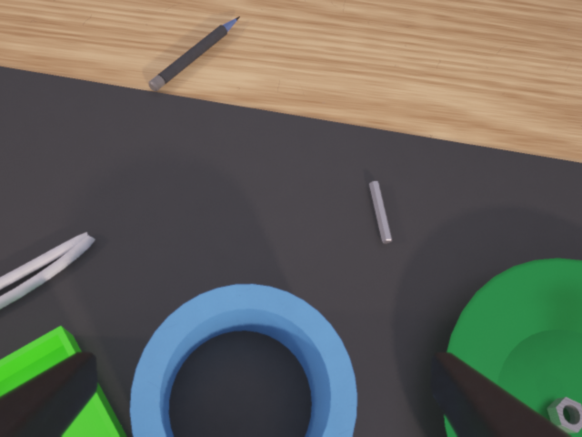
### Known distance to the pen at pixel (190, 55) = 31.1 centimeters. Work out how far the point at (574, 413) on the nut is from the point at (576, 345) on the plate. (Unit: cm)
3.8

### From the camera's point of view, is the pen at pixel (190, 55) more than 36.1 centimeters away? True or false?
False

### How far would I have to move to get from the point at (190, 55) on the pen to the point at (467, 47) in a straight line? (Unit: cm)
20.5

